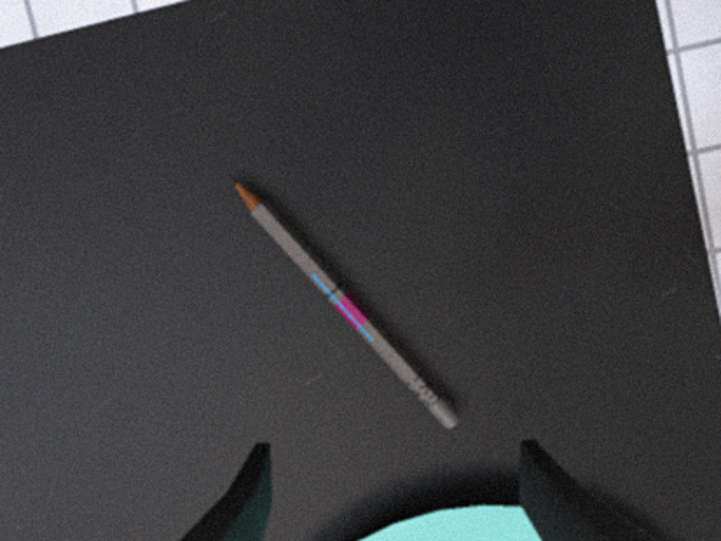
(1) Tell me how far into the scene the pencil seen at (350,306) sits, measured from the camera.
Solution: 19.1 centimeters
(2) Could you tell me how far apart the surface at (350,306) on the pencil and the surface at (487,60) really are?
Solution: 12.1 centimeters
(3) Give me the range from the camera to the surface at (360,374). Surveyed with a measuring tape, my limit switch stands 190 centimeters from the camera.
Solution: 20.3 centimeters
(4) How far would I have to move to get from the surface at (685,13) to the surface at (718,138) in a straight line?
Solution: 5.6 centimeters
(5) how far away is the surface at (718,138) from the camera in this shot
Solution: 19.6 centimeters
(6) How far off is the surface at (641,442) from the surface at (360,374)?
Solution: 13.1 centimeters
